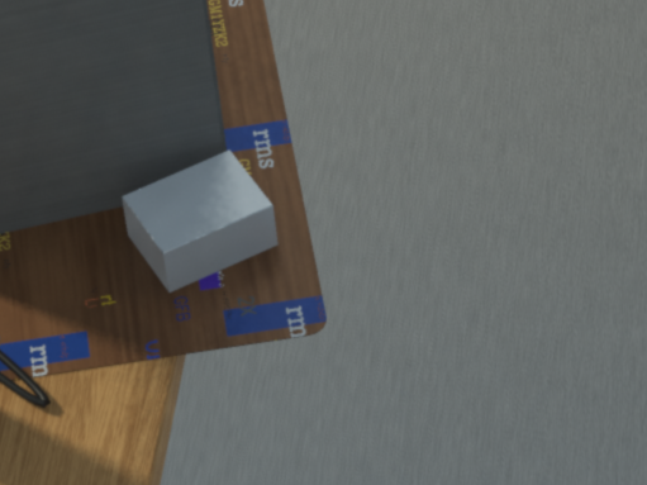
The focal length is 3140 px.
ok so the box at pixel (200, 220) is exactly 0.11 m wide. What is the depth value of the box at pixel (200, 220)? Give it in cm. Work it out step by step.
Physical size ≈ 11.0 cm (given)
Endpoints: (138, 247), (262, 193)
Size in pixels = √((262 − 138)² + (247 − 193)²) = 135 px
Distance from the camera = focal length × physical size ÷ size in pixels = 3140 × 11.0 ÷ 135 = 255.9 cm
